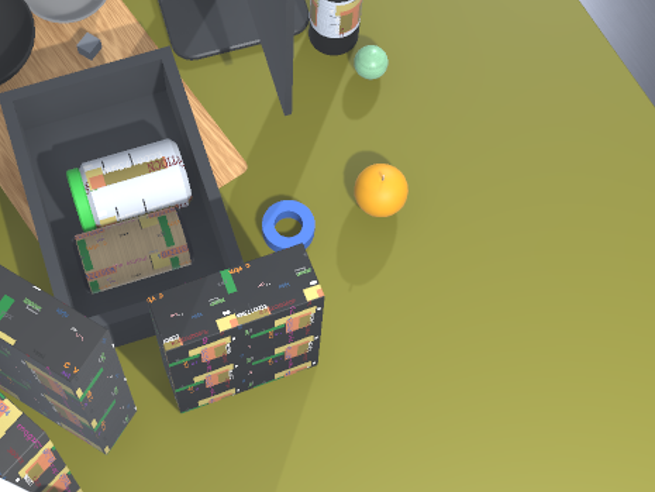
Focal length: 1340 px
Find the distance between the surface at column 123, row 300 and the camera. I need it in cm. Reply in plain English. The depth is 146.8 cm.
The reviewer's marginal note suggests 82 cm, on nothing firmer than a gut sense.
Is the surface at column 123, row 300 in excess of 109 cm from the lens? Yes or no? Yes.
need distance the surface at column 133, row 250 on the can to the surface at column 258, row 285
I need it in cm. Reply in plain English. They're about 22.4 cm apart.
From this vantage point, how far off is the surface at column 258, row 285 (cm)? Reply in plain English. It's roughly 125.3 cm from the lens.
